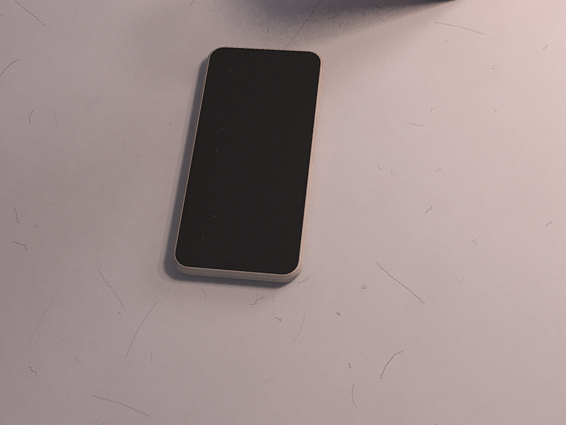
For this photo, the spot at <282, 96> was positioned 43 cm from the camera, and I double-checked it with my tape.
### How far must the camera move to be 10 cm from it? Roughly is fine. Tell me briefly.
That comes to 33 cm.

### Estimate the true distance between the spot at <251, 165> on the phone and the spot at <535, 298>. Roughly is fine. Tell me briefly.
I get 15 cm.

